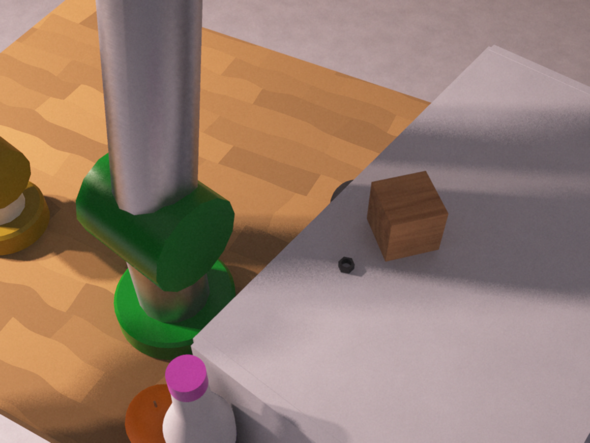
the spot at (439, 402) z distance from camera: 55.1 centimeters
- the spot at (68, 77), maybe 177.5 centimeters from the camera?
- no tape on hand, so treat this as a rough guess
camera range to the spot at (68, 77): 107.6 centimeters
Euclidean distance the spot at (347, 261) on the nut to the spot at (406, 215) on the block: 6.9 centimeters
